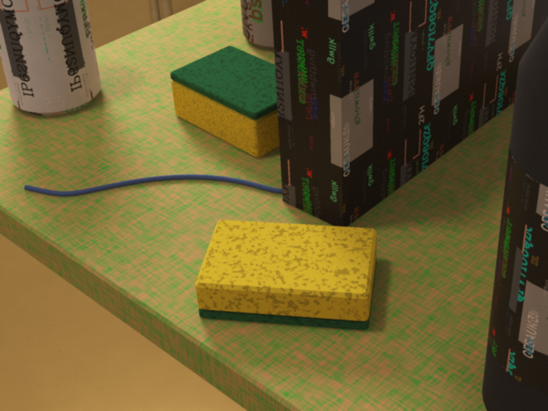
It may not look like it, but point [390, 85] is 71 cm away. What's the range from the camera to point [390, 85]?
71 cm.
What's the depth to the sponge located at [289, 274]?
65 cm.
